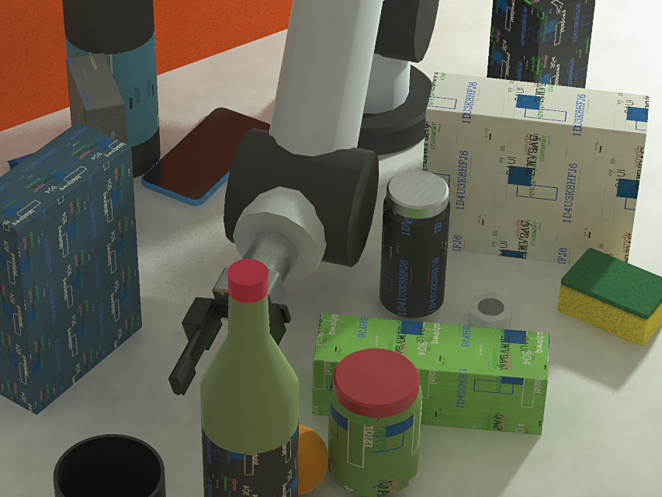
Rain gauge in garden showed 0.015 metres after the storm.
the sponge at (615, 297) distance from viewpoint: 1.8 metres.
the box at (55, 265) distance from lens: 1.7 metres.
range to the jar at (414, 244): 1.8 metres.
